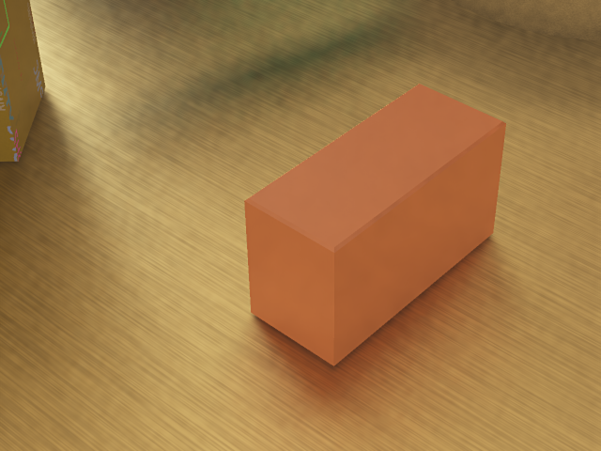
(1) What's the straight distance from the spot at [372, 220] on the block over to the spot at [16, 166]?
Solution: 181 millimetres
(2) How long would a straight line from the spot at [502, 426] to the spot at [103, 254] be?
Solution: 162 millimetres
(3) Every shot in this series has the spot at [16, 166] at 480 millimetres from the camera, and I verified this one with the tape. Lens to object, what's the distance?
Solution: 480 millimetres
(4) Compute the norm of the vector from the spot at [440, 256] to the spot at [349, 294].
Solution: 53 millimetres
